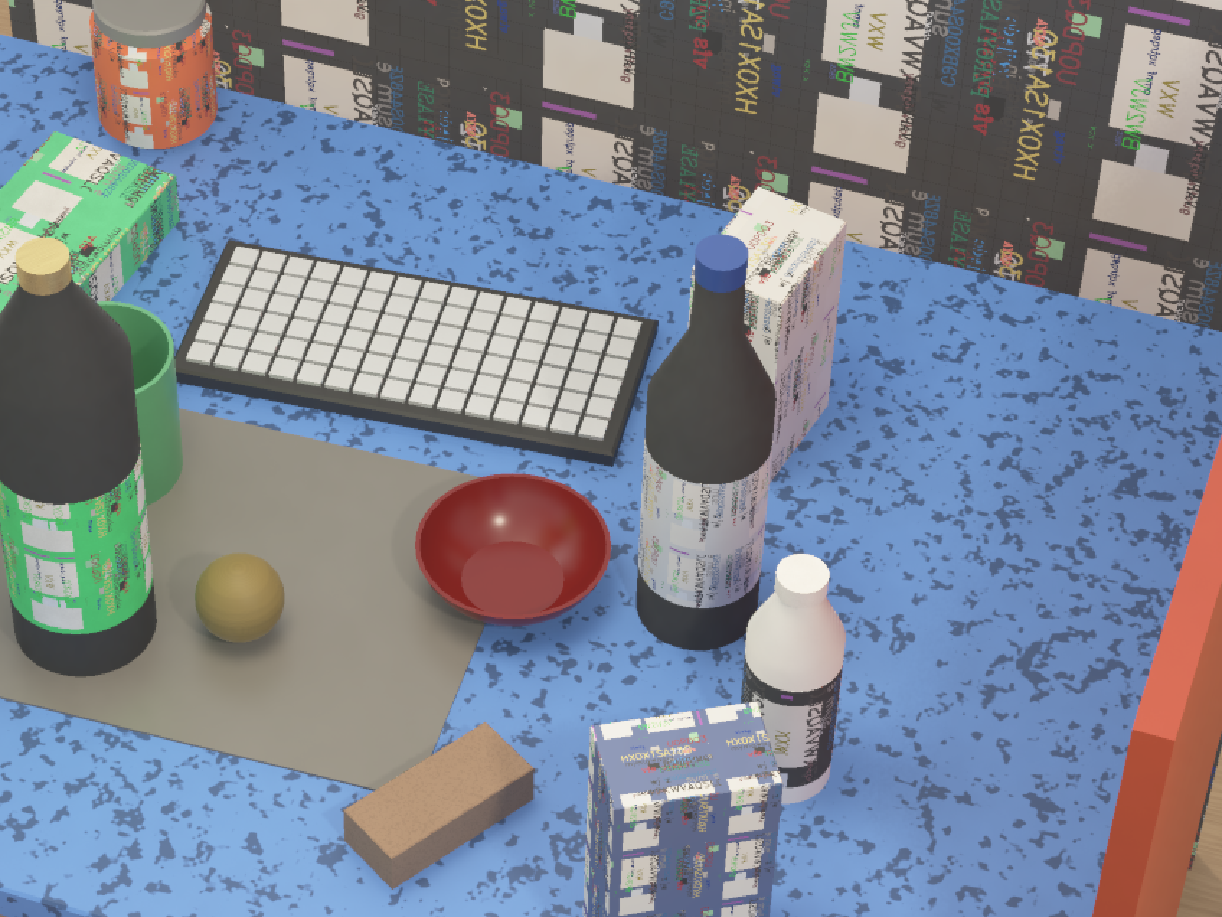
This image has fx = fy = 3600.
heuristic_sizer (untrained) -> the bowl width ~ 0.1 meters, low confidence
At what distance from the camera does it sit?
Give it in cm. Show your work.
Physical span ≈ 12.1 cm
Opposite edges: (415, 550), (610, 550)
Span in the image = 610 − 415 = 195 px
Distance = focal length × physical span / span in the image = 3600 × 12.1 / 195 = 223.4 cm
